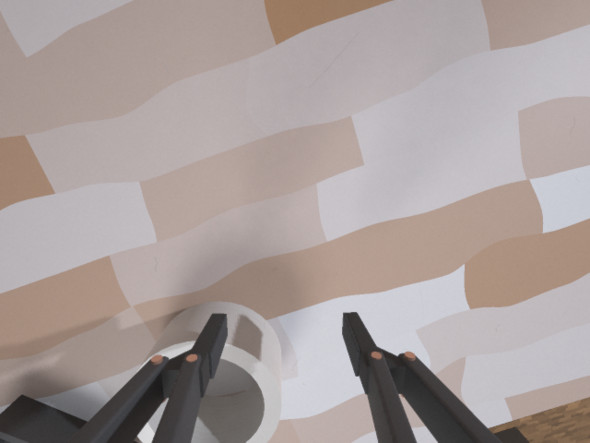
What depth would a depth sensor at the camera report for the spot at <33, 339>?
0.219 metres
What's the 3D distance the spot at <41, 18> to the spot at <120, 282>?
0.174 metres
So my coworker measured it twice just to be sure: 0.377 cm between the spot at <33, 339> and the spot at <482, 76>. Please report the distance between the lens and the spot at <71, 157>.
0.192 metres
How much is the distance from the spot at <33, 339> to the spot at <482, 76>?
That 0.377 cm doesn't fit this picture. I'd estimate 0.377 metres.
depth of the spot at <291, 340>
0.23 metres
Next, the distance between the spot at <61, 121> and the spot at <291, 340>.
0.223 metres
